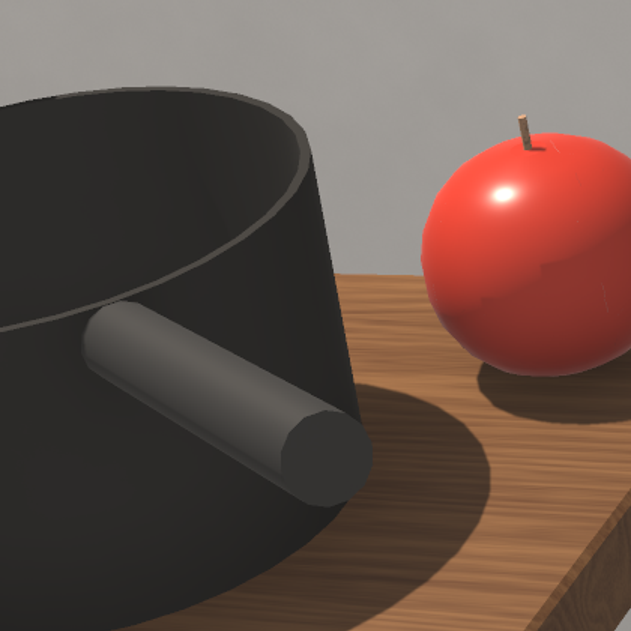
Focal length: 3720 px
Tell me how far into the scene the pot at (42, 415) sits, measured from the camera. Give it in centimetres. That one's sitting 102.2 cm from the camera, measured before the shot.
102.2
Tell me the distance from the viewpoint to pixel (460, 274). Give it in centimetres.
111.4
